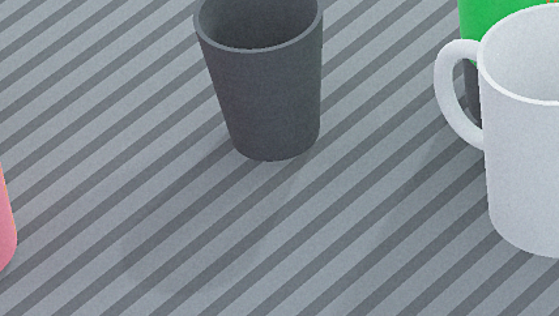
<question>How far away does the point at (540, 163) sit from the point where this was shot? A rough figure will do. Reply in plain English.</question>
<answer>The camera is 1.3 m from the point at (540, 163).</answer>
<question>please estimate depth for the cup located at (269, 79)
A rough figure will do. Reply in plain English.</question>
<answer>Close to 1.4 m.</answer>
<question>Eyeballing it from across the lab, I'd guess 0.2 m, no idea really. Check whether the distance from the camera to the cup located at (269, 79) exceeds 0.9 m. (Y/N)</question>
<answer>Y</answer>
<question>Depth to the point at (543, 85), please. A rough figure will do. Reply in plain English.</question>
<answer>About 1.4 m.</answer>
